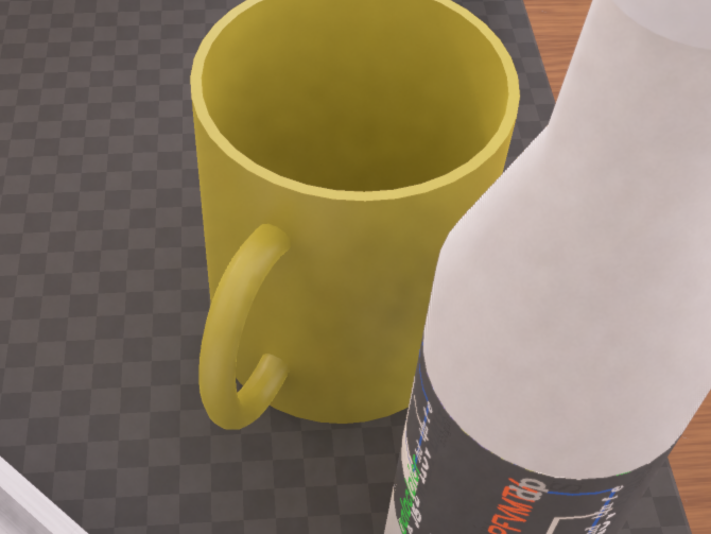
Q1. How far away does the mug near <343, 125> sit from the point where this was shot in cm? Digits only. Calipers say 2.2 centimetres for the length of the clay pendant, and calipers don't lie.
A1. 35.5

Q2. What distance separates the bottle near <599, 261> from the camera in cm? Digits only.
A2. 17.4

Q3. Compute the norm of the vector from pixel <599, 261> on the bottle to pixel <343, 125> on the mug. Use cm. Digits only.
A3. 19.3

